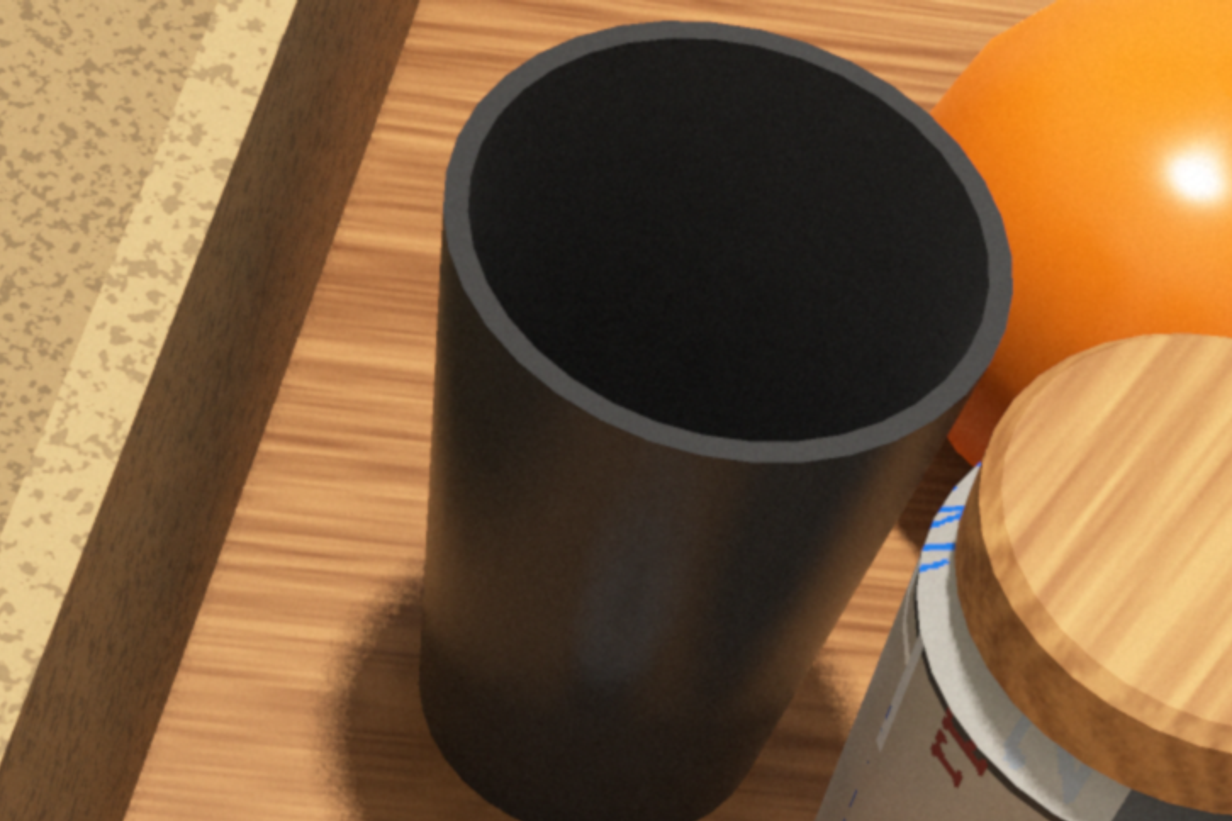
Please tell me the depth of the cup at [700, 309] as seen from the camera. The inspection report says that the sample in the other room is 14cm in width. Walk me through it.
Real size ≈ 6.4 cm
Endpoints: (433, 420), (940, 446)
Apparent size = √((940 − 433)² + (446 − 420)²) = 508 px
Focal length ≈ 4000 px
Distance from the camera = focal length × real size / apparent size = 4000 × 6.4 / 508 = 50.4 cm
